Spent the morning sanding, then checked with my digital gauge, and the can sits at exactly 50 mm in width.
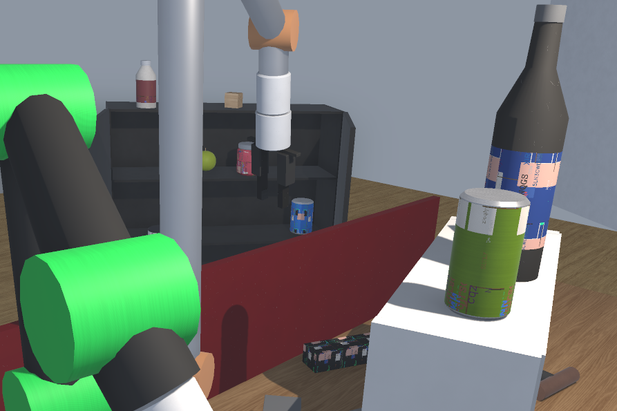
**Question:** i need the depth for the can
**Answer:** 515 mm

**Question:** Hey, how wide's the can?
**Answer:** 50 mm

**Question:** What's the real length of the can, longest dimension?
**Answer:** 101 mm

